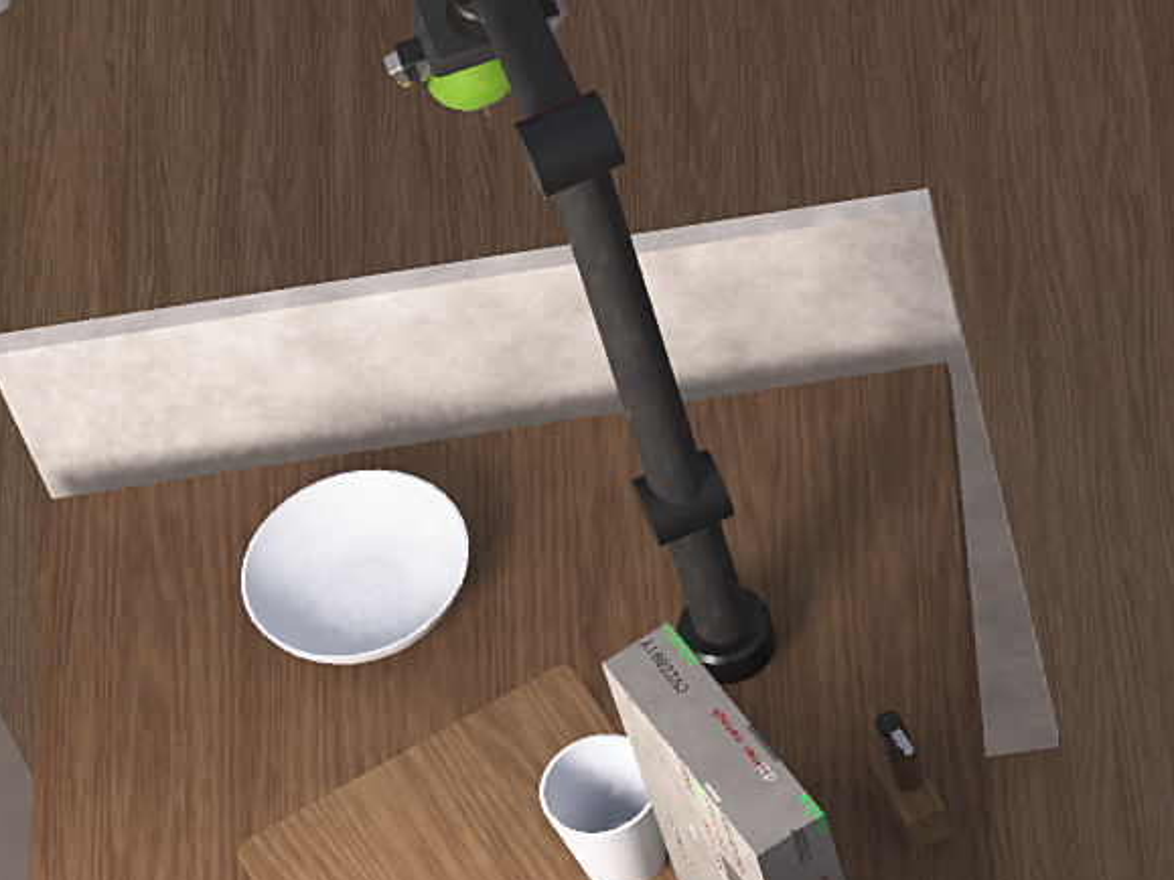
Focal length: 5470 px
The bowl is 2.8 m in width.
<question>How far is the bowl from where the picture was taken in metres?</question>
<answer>Around 4.24 m.</answer>
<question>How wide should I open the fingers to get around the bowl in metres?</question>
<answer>About 0.17 m, going by the photo. Is 2.8 m a typo?</answer>
